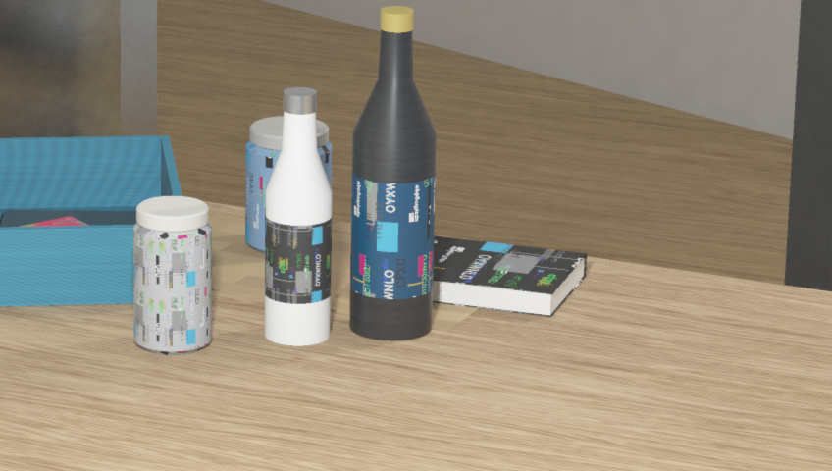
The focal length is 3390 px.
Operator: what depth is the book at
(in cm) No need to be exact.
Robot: It's 320 centimeters away.
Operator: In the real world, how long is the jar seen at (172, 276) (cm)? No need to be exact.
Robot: 14 centimeters or so.
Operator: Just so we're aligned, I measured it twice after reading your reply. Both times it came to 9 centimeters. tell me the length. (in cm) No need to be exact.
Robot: 9 centimeters.
